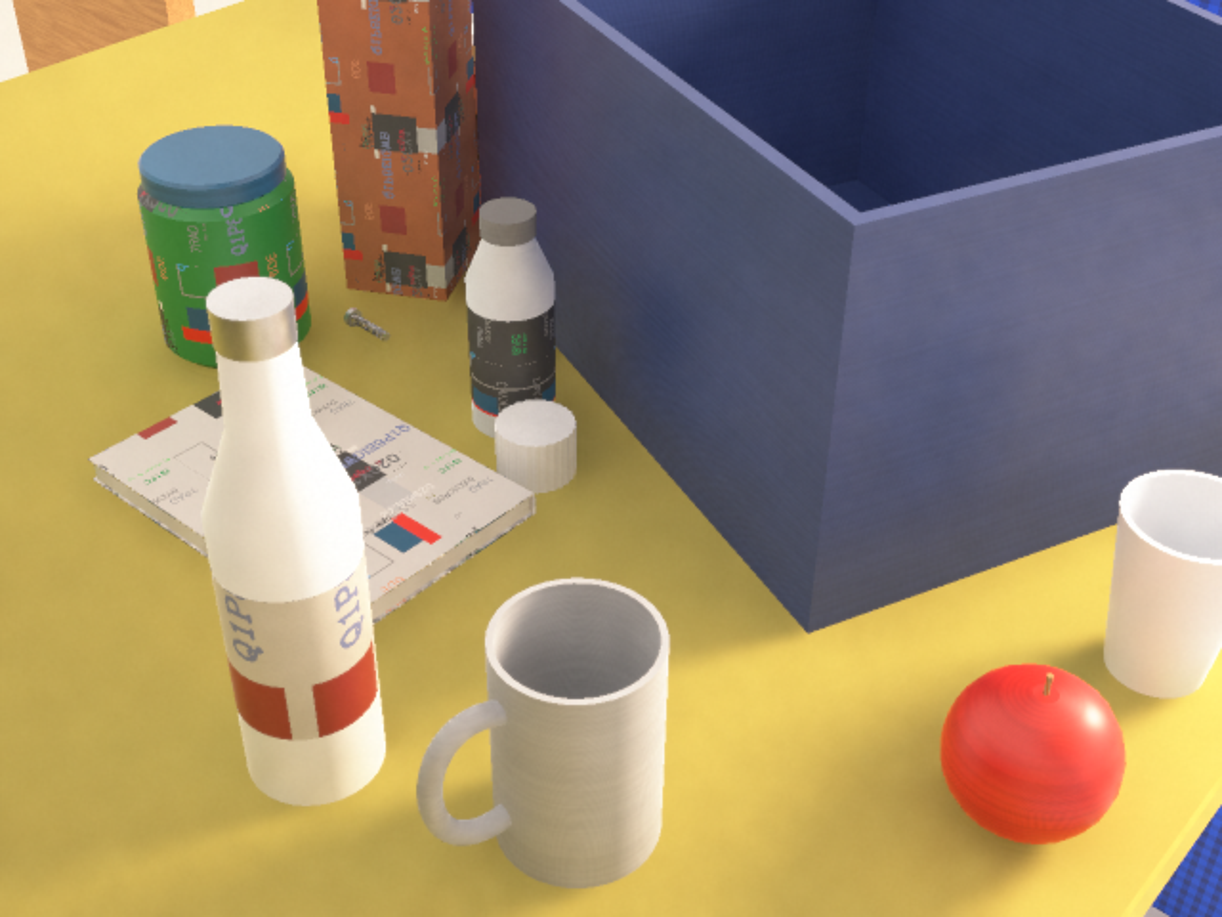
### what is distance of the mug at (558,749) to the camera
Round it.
around 58 cm

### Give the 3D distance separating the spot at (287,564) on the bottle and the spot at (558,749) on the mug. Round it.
around 12 cm

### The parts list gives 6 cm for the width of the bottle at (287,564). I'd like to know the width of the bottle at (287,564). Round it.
6 cm

